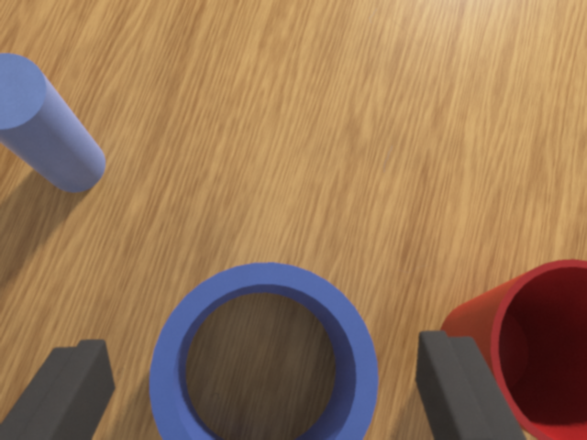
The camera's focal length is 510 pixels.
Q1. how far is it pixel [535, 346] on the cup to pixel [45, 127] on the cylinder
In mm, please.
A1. 253 millimeters

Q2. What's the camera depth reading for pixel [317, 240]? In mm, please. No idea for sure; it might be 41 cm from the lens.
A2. 275 millimeters

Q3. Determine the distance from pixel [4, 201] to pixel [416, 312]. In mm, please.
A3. 223 millimeters

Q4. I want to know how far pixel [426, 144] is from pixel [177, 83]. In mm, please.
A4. 146 millimeters

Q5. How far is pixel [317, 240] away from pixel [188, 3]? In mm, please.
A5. 158 millimeters

